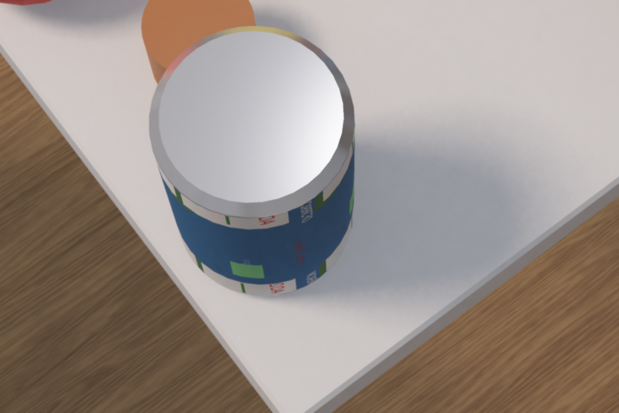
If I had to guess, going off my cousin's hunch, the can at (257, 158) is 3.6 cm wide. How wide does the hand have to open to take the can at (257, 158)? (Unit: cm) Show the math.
Depth ≈ 56.7 cm
Opposite edges: (156, 160), (354, 160)
Apparent size = 354 − 156 = 198 px
Focal length ≈ 1580 px
Real size = depth × apparent size ÷ focal length = 56.7 × 198 ÷ 1580 = 7.1 cm
